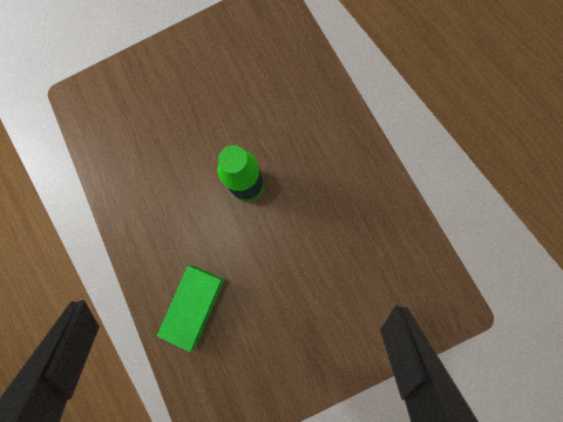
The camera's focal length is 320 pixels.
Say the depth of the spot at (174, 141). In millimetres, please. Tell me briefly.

The distance between the lens and the spot at (174, 141) is 448 mm.

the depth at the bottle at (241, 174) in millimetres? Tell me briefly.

The bottle at (241, 174) sits 334 mm from the camera.

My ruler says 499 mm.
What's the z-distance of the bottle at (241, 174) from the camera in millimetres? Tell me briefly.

The camera is separated from the bottle at (241, 174) by 499 mm.

